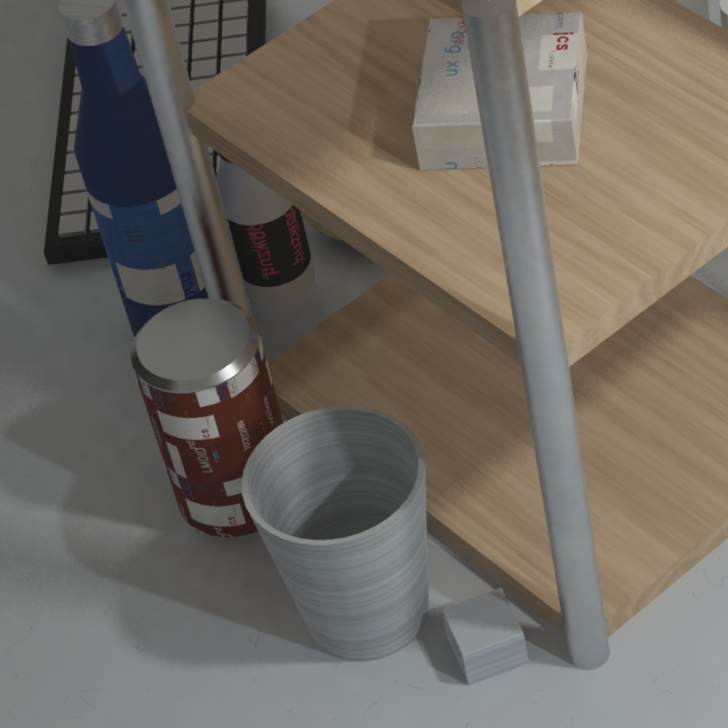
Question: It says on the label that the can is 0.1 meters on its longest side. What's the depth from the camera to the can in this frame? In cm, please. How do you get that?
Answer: Physical size = 10.0 cm (your figure)
Edge pixels: (183, 302), (246, 536)
Size in the image = √((246 - 183)² + (536 - 302)²) = 242 px
Focal length ≈ 2460 px
Depth = focal length · physical size / size in the image = 2460 · 10.0 / 242 = 101.7 cm
